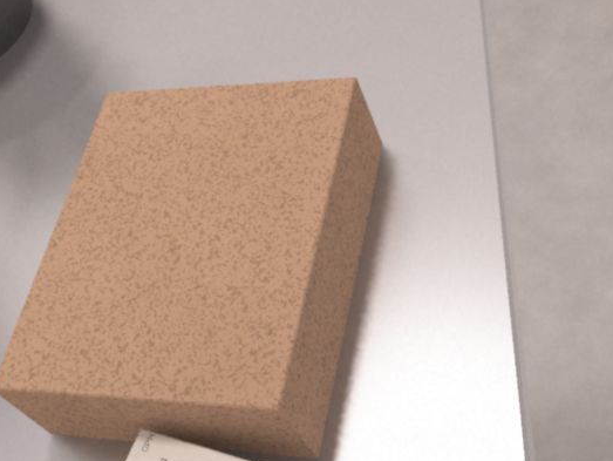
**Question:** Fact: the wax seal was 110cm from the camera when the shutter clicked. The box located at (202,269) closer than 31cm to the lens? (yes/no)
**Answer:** No

